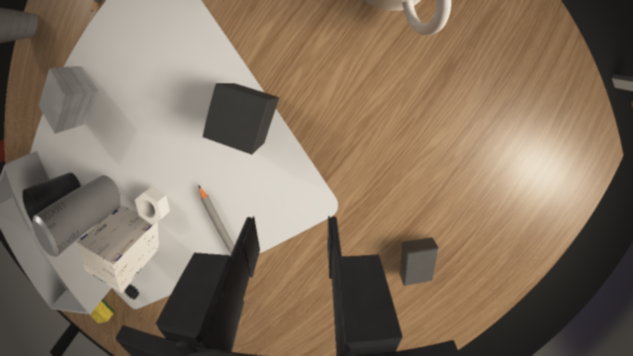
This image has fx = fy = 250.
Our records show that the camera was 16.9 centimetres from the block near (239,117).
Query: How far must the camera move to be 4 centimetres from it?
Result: 12.9 centimetres
